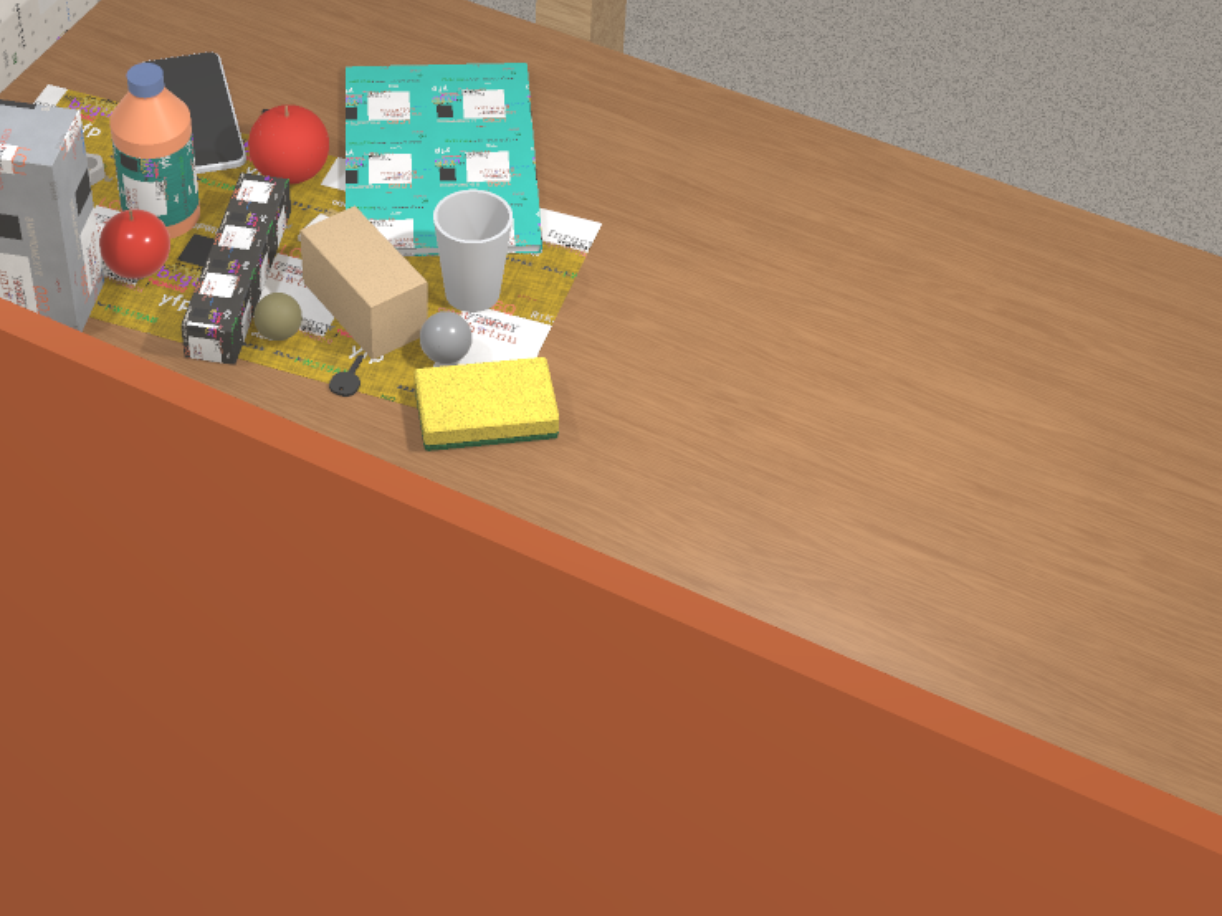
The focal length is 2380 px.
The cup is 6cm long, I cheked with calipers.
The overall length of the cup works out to 6cm.
